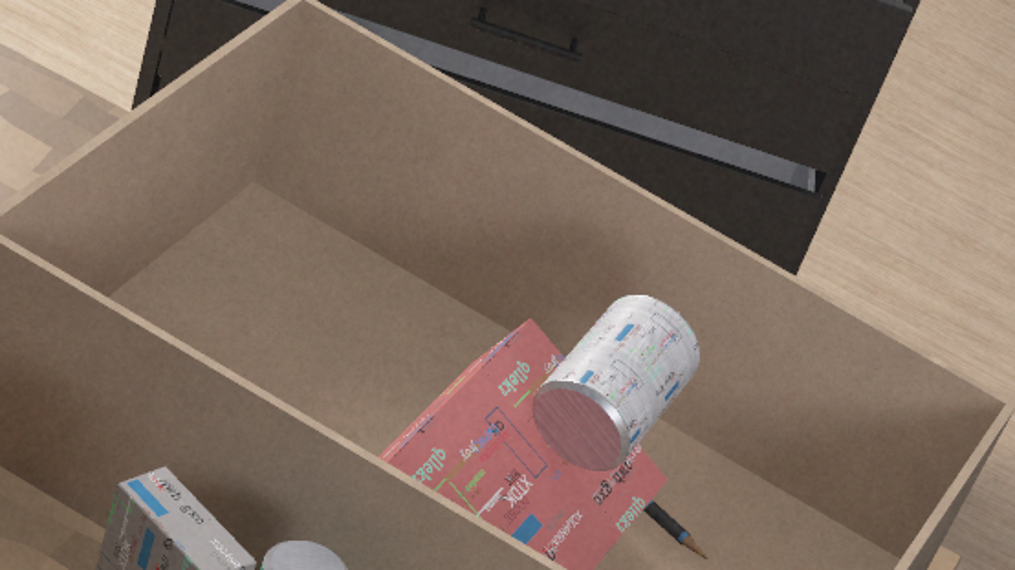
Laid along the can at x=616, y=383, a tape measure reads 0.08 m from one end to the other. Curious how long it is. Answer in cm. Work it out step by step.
Actual span = 8.0 cm, as given
There's nothing to calculate: the length is 8.0 cm.
